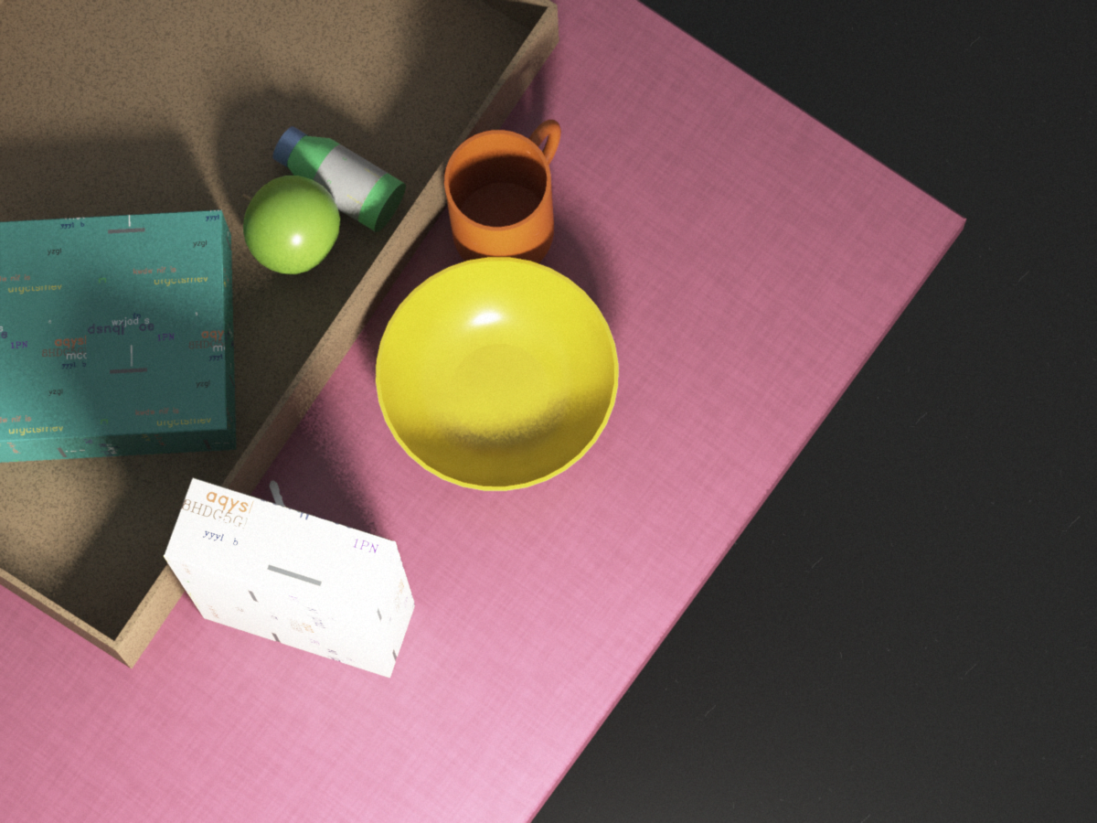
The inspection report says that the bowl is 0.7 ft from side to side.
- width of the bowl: 0.7 ft
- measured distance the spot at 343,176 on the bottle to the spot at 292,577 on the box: 1.5 ft
